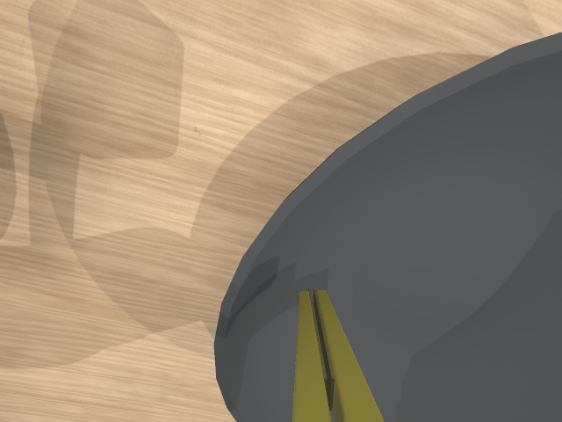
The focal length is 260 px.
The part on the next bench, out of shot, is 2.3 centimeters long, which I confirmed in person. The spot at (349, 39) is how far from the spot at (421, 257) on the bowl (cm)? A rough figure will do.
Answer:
10 centimeters
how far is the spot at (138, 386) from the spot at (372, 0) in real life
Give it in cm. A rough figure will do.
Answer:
24 centimeters
